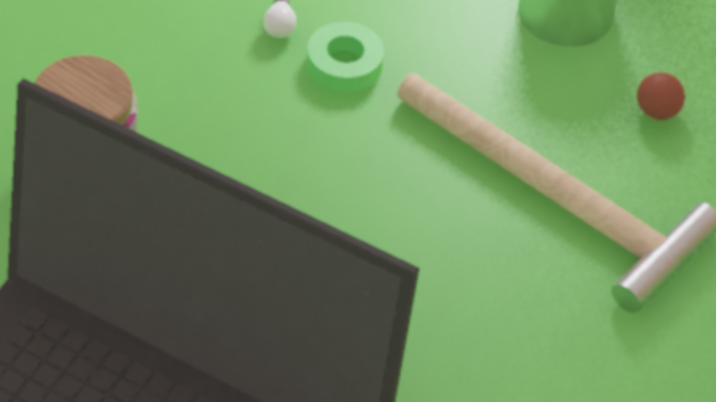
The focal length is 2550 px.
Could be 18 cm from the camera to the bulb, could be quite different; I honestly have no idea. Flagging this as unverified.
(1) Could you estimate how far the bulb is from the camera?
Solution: About 216 cm from the camera.
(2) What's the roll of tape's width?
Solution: I'd put it at 6 cm.
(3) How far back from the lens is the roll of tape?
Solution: It's about 212 cm away.
